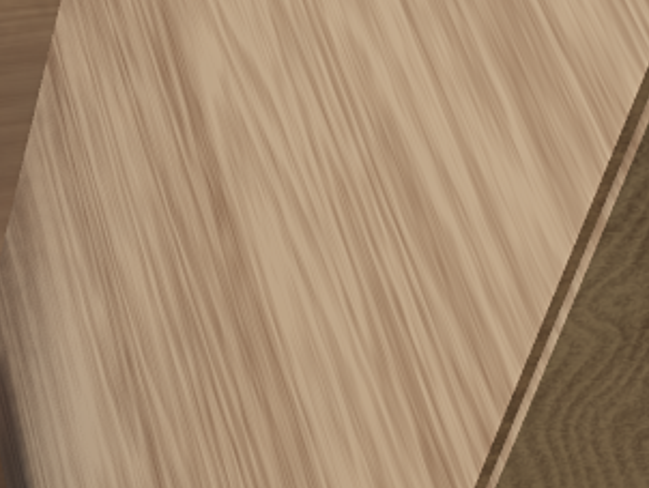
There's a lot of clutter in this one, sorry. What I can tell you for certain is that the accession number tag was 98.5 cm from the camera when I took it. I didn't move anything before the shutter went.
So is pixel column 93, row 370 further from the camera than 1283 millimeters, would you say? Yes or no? no
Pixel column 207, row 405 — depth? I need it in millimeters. 937
